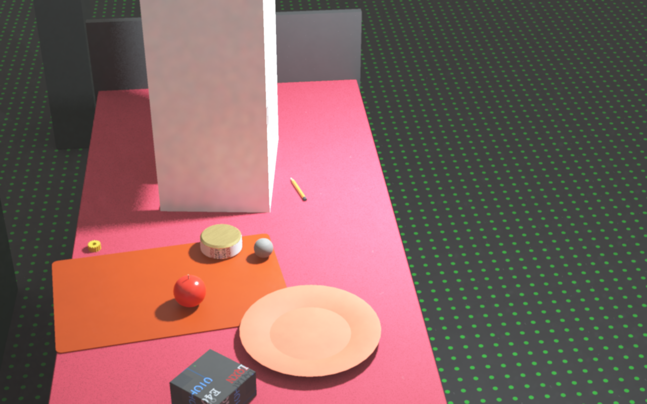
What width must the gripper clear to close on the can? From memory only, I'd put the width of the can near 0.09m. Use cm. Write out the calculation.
Distance from the camera ≈ 218.3 cm
Endpoints: (200, 241), (241, 241)
Size in the image = 241 − 200 = 41 px
Focal length ≈ 1080 px
Actual size = distance from the camera × size in the image ÷ focal length = 218.3 × 41 ÷ 1080 = 8.3 cm
